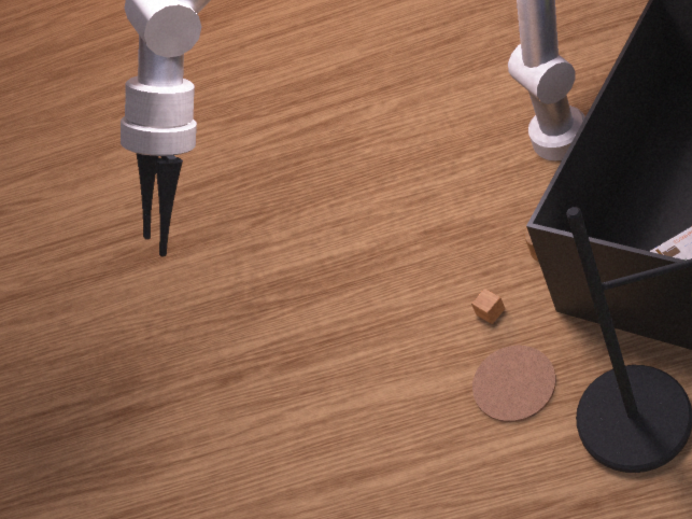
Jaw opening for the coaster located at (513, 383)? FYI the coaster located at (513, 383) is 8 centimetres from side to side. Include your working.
Actual size ~ 8.0 cm (from the question)
So the width is 8.0 cm.
